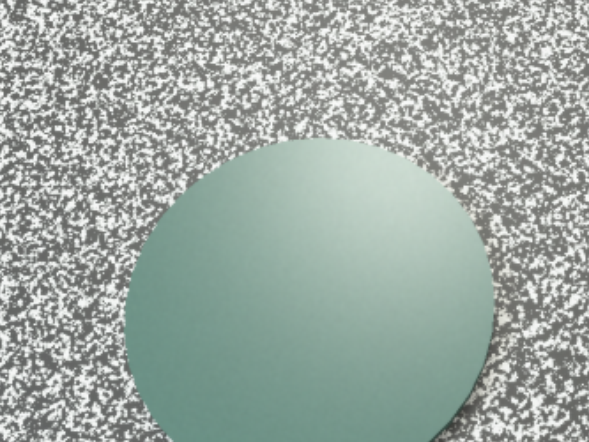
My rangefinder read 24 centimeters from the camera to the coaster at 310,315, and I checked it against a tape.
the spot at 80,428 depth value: 24 centimeters
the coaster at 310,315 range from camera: 24 centimeters
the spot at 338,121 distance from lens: 26 centimeters
